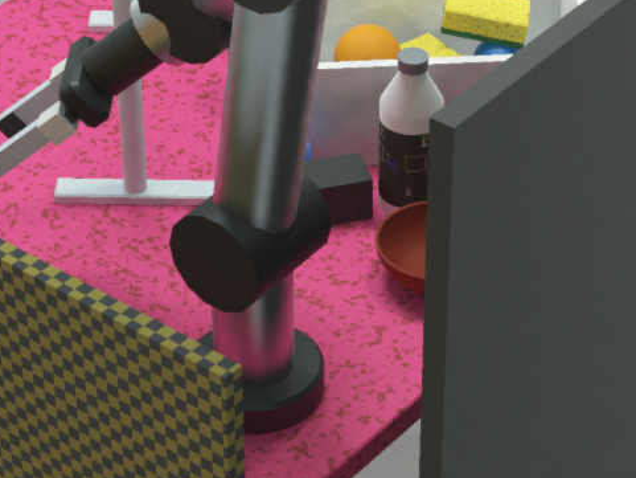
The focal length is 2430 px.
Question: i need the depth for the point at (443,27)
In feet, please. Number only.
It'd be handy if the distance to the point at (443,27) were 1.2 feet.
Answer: 8.2

